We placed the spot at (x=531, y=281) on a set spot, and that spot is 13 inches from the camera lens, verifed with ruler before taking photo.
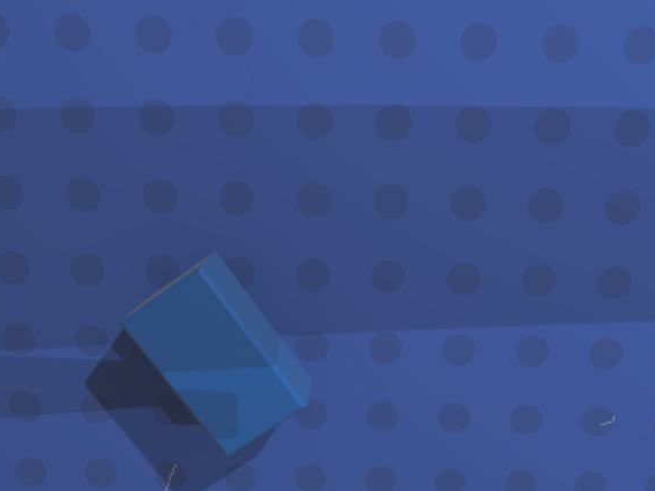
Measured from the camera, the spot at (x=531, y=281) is 13 inches away.
